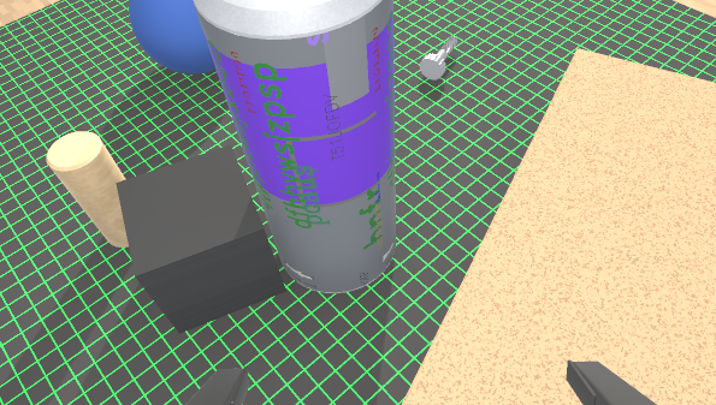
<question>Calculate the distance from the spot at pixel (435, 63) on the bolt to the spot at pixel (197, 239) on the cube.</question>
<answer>17.4 cm.</answer>
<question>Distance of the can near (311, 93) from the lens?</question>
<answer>14.2 cm.</answer>
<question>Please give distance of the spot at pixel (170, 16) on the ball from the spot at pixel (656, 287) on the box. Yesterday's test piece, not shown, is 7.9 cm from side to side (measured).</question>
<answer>25.5 cm.</answer>
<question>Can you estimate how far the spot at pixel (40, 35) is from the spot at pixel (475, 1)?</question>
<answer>29.1 cm.</answer>
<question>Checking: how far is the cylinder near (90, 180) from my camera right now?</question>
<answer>21.8 cm.</answer>
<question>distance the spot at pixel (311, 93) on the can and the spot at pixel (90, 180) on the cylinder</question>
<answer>12.3 cm.</answer>
